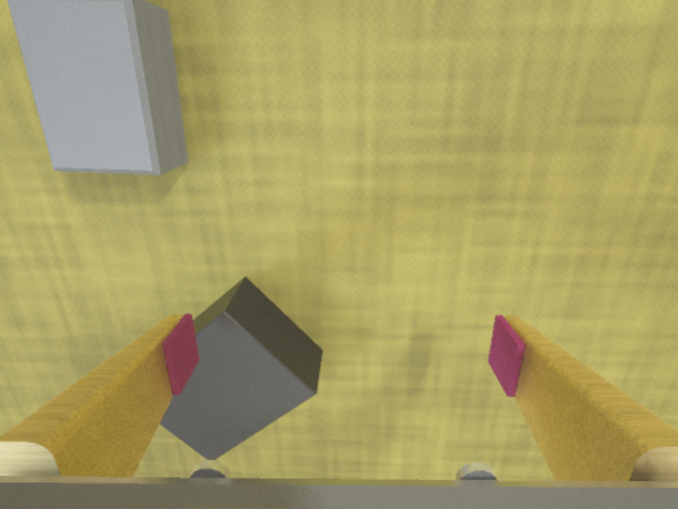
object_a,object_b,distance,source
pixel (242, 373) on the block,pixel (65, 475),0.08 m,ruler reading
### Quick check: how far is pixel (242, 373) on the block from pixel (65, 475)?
0.08 m.

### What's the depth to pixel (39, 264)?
About 0.17 m.

